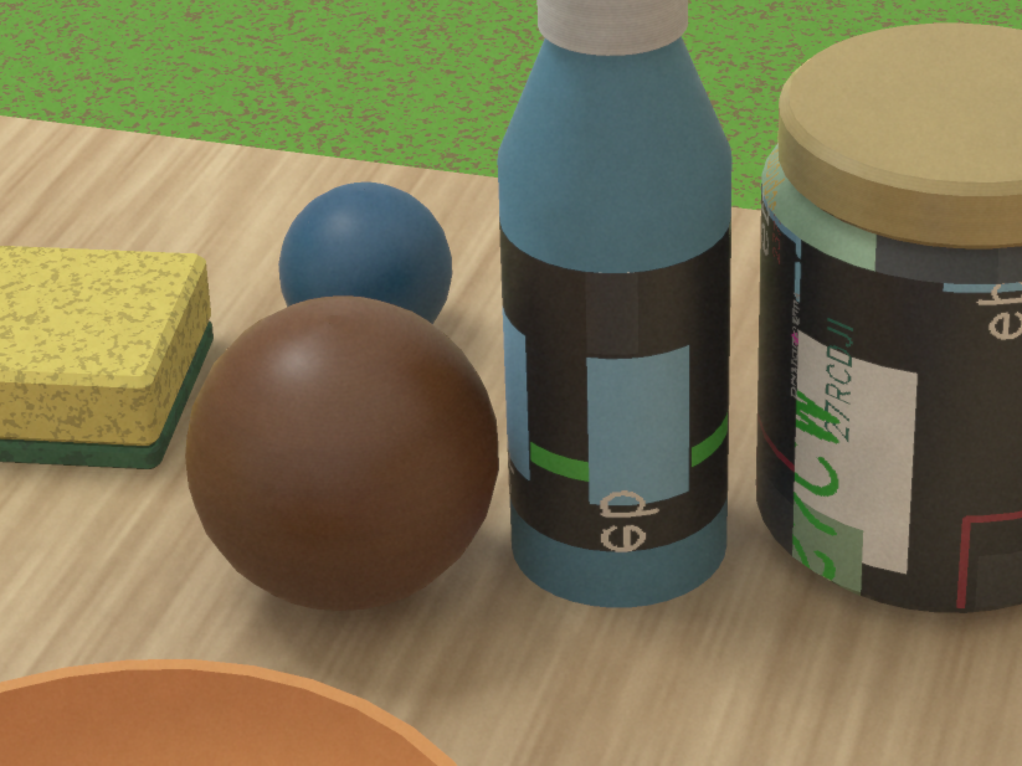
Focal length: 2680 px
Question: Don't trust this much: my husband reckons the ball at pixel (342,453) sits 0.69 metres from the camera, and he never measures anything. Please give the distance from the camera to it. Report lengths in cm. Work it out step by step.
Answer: True size ≈ 6.5 cm
Endpoints: (232, 564), (453, 343)
Size in pixels = √((453 - 232)² + (564 - 343)²) = 313 px
Distance = focal length · true size / size in pixels = 2680 · 6.5 / 313 = 55.7 cm
